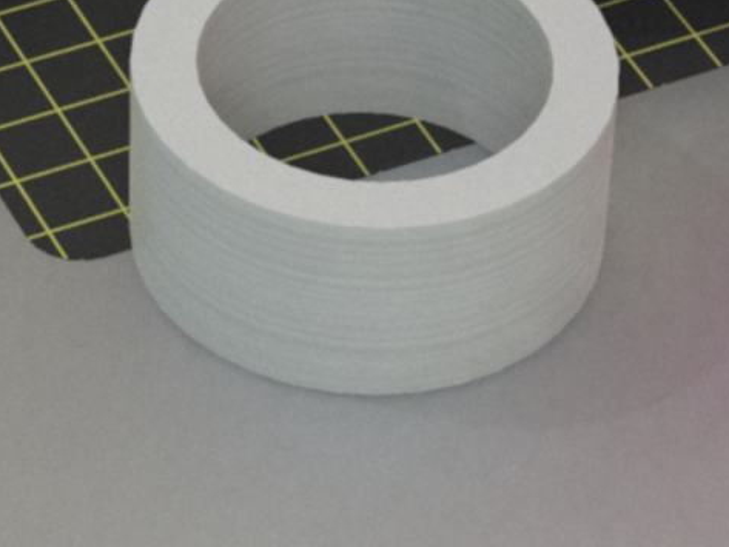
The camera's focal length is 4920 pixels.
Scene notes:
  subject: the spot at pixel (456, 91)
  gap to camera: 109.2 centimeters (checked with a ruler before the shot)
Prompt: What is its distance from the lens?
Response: 109.2 centimeters

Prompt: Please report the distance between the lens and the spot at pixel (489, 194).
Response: 101.4 centimeters

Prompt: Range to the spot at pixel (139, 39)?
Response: 104.6 centimeters

